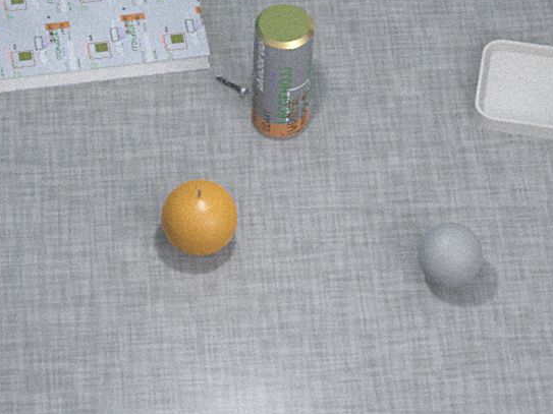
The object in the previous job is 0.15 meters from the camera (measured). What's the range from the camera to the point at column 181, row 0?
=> approx. 2.2 meters
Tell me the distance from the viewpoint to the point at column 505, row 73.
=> approx. 2.18 meters
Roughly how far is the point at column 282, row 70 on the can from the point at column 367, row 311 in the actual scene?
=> approx. 0.23 meters
